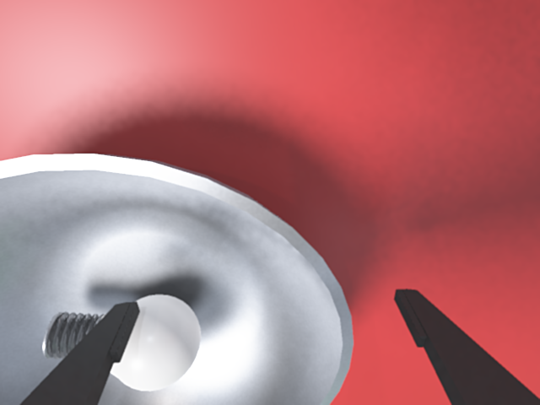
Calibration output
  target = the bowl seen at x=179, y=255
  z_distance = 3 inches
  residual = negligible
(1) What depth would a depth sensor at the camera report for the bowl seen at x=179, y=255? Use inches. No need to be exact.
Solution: 3 inches
